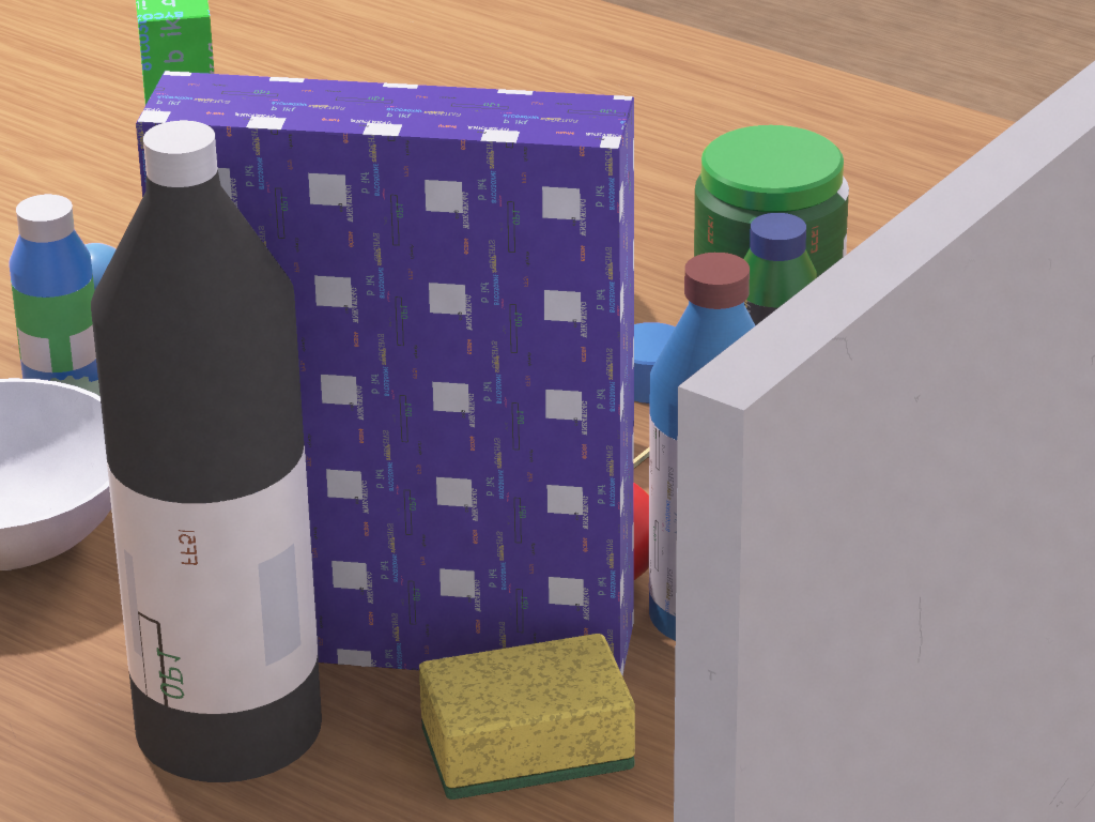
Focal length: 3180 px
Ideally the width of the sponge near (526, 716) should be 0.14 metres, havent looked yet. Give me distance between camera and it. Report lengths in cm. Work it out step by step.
Actual size ≈ 6.6 cm
Edge pixels: (516, 647), (539, 784)
Size in the image = √((539 - 516)² + (784 - 647)²) = 139 px
Depth = focal length × actual size / size in the image = 3180 × 6.6 / 139 = 151.0 cm
